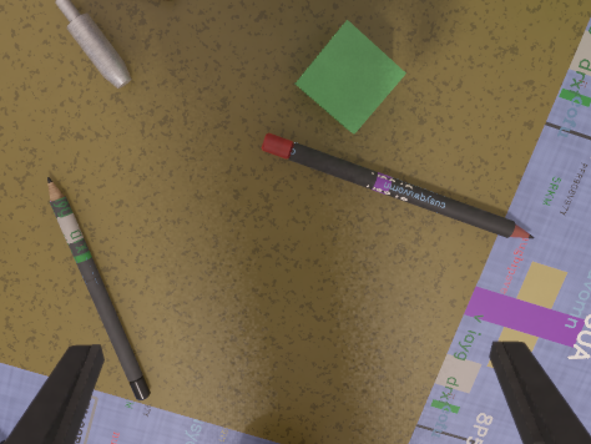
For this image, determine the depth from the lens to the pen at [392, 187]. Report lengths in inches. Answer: ~10 inches
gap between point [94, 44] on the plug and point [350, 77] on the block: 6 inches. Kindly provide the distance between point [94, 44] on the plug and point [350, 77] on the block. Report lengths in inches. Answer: 6 inches
